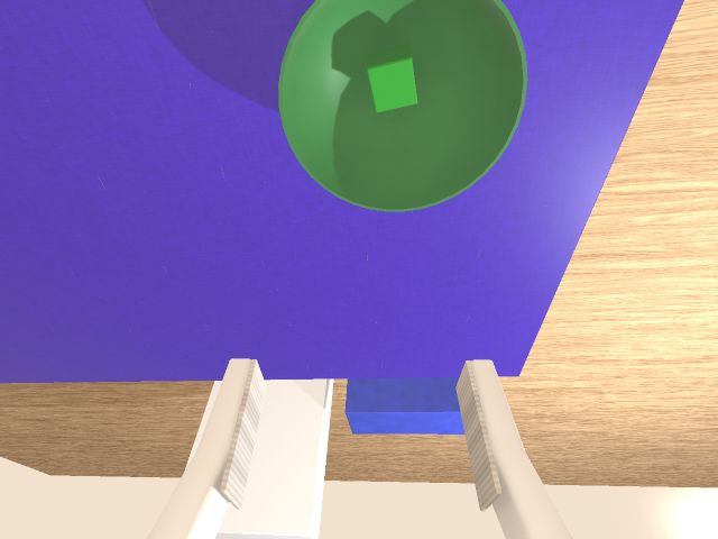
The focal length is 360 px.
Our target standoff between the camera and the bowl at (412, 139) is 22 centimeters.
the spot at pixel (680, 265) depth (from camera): 145.6 centimeters
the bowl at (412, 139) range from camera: 37.7 centimeters
